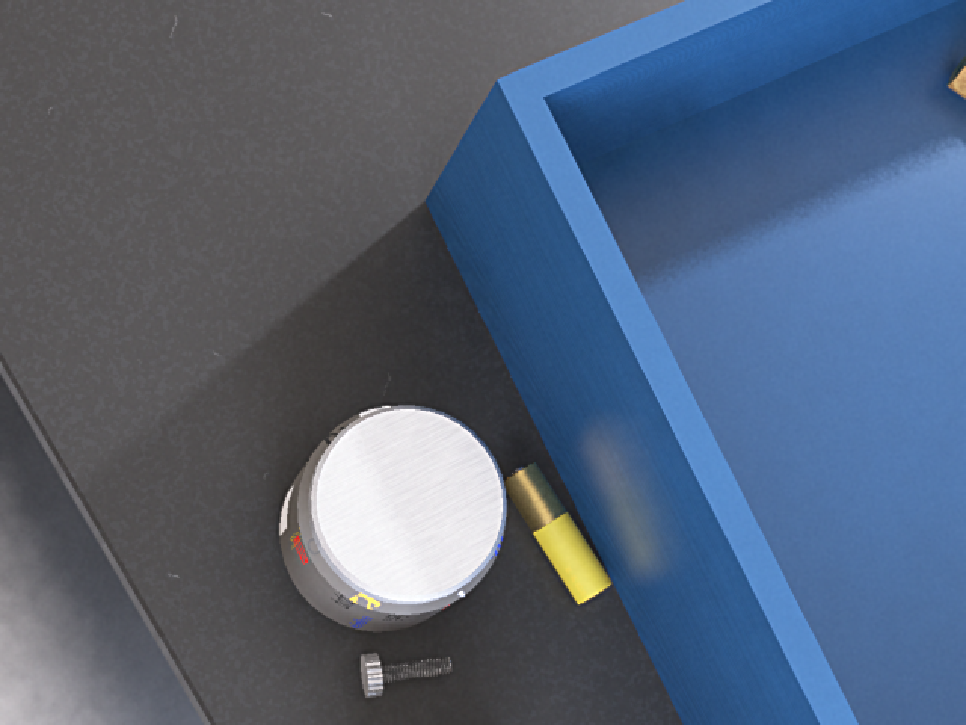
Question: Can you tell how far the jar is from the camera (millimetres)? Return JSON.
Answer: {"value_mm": 936}

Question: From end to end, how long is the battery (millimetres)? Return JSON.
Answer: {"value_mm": 66}

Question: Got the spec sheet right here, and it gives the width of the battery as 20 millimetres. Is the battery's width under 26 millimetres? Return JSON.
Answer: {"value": true}

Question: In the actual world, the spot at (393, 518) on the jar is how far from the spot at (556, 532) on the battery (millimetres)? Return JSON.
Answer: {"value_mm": 126}

